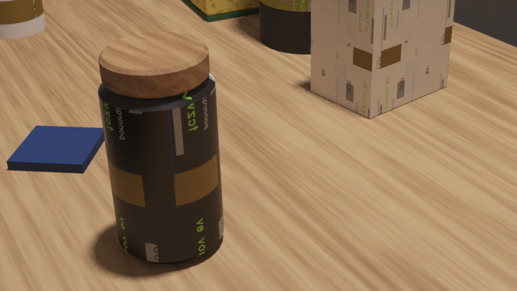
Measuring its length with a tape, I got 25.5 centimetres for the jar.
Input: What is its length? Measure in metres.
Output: 0.255
